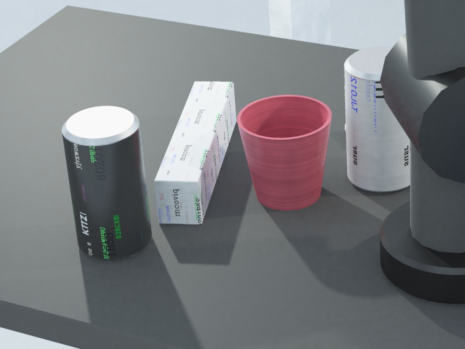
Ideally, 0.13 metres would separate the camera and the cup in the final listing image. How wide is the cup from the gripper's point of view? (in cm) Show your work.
Depth ≈ 129.0 cm
Edge pixels: (244, 146), (325, 157)
Apparent size = sqrt((325 - 244)^2 + (157 - 146)^2) = 82 px
Focal length ≈ 1440 px
Real size = depth * apparent size / focal length = 129.0 * 82 / 1440 = 7.3 cm
